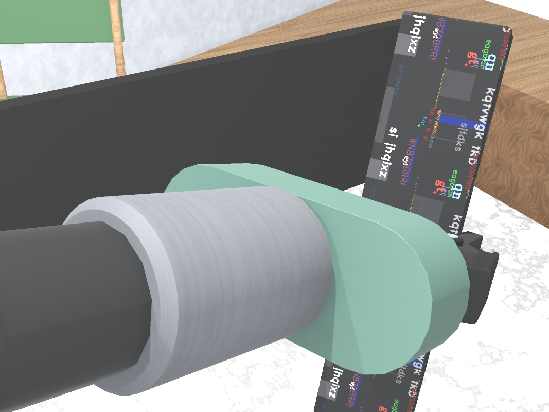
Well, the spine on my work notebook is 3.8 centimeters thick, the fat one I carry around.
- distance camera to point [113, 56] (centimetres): 326.4
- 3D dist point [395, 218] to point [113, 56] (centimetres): 325.7
